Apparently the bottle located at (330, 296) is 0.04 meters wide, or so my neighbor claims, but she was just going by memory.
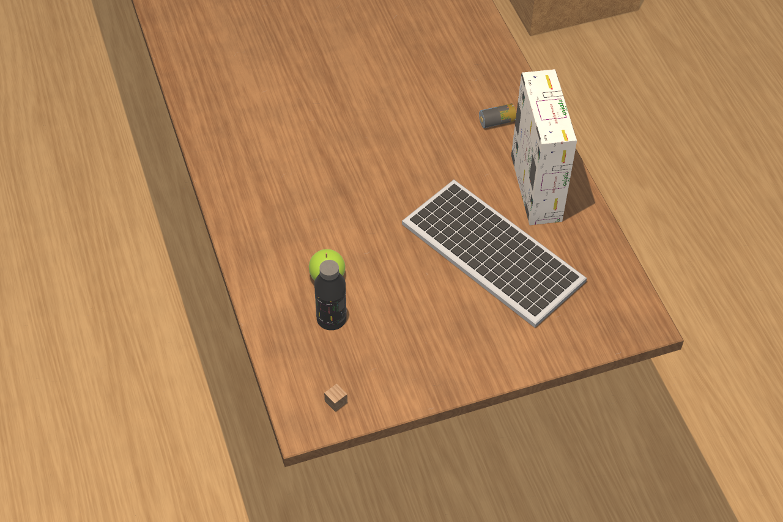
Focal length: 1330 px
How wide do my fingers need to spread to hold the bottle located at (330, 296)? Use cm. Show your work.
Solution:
Distance ≈ 208.2 cm
Opposite edges: (315, 295), (346, 294)
Apparent size = √((346 − 315)² + (295 − 294)²) = 31 px
Physical size = distance × apparent size / focal length = 208.2 × 31 / 1330 = 4.9 cm
